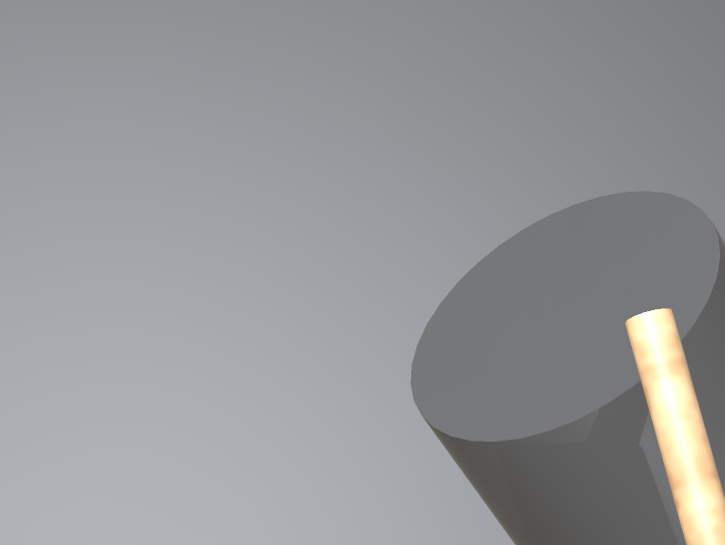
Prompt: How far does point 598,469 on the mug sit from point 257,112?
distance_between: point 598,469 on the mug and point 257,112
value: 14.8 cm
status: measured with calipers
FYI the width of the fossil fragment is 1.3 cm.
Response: 14.8 cm

